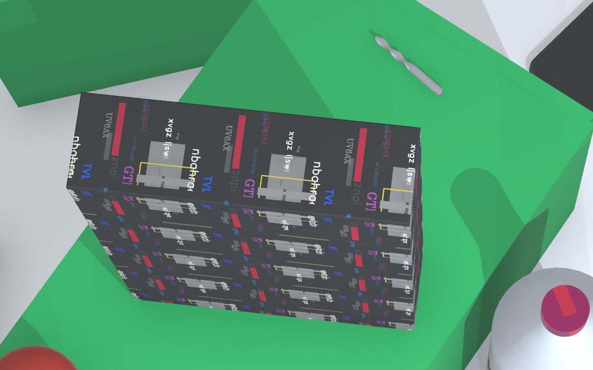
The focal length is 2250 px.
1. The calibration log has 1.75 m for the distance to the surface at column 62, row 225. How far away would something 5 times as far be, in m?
8.75 m
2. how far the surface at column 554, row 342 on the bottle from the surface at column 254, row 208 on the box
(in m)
around 0.3 m
